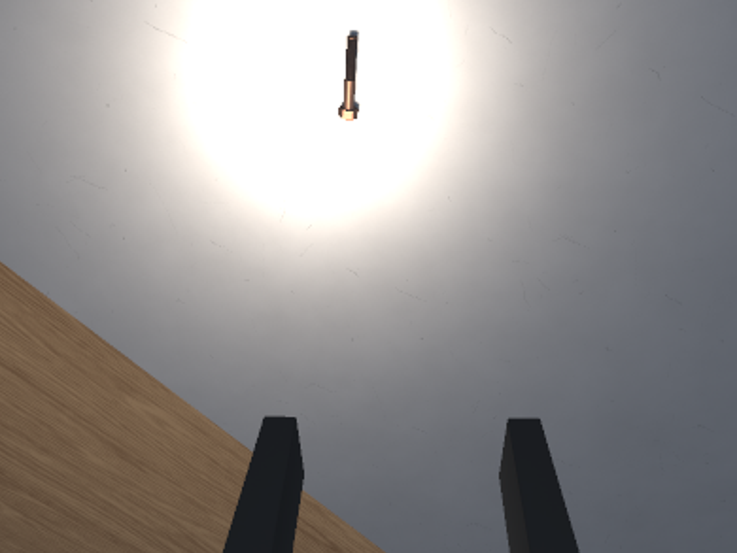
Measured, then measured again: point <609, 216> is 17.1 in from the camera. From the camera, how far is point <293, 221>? approx. 17.9 in
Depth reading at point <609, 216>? 17.1 in
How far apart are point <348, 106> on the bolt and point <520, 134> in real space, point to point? approx. 4.4 in
